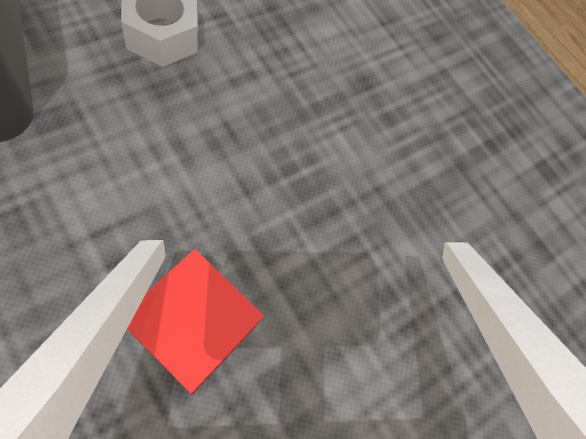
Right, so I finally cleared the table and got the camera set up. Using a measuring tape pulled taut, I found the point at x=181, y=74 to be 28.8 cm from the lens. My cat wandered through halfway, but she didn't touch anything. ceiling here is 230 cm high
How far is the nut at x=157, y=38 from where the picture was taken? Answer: Approximately 26.7 cm.
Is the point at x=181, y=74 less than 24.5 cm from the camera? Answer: No.
